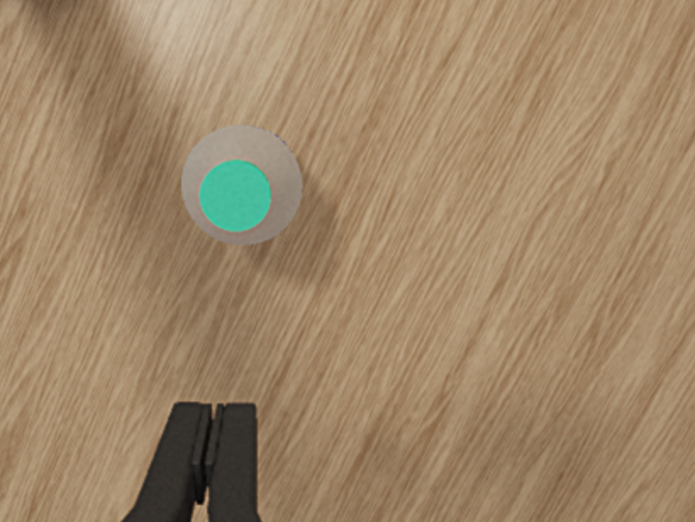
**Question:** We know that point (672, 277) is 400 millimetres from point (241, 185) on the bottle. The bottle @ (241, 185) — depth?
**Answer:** The depth is 273 millimetres.

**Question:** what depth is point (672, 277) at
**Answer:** The camera is 508 millimetres from point (672, 277).

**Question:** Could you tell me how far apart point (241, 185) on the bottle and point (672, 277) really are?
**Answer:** It's 400 millimetres, as stated.

